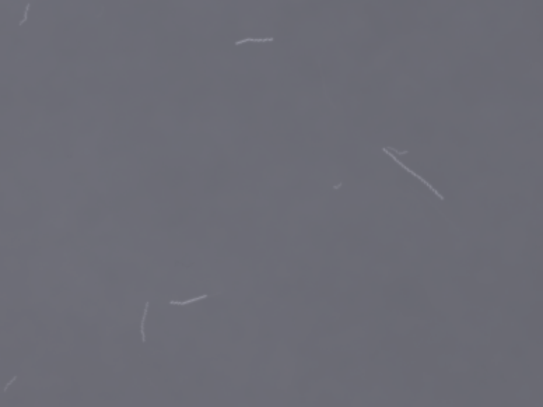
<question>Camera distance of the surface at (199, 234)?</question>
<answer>roughly 1.44 meters</answer>
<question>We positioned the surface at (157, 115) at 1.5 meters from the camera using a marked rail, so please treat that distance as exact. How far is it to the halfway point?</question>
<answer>0.75 meters</answer>
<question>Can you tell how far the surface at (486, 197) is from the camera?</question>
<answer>roughly 1.49 meters</answer>
